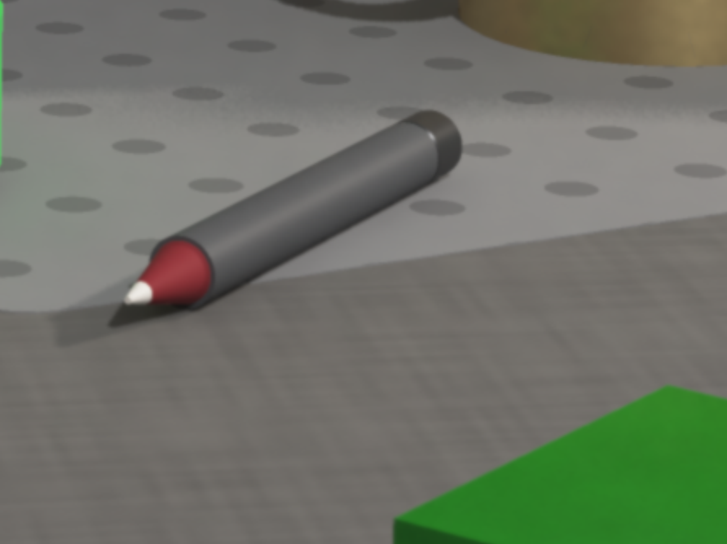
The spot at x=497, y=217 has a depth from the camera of 29.3in.
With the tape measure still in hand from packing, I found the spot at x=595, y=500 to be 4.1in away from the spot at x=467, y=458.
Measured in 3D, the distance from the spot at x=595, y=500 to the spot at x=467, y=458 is 4.1in.
